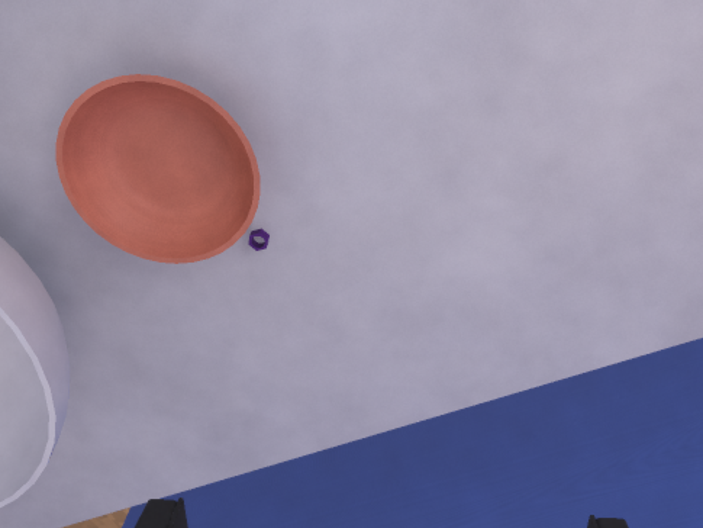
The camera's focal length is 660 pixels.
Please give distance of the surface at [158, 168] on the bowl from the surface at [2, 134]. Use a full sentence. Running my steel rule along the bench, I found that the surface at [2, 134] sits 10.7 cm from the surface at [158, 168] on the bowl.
From the surface at [158, 168] on the bowl to the surface at [2, 134] it is 10.7 cm.
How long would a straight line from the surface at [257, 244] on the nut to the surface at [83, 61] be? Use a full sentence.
As the crow flies, the surface at [257, 244] on the nut to the surface at [83, 61] is 16.2 cm.
